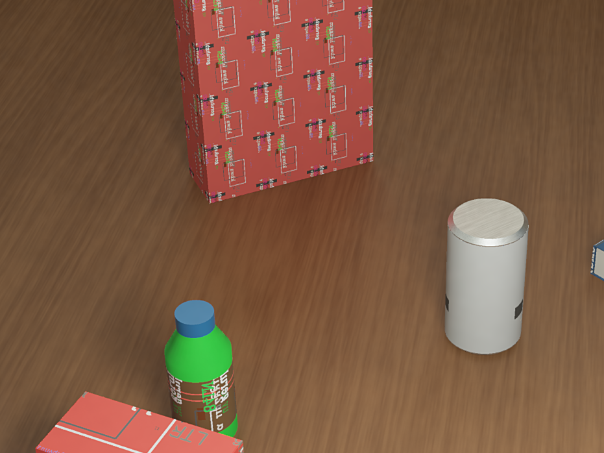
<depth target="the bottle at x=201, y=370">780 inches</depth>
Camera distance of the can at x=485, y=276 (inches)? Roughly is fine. 46 inches
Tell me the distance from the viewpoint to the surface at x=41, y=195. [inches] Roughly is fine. 57 inches
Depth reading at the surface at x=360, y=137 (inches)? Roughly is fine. 57 inches
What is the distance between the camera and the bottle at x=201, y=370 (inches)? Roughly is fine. I think there's been a mix-up: it looks like 43 inches, not 780 inches.
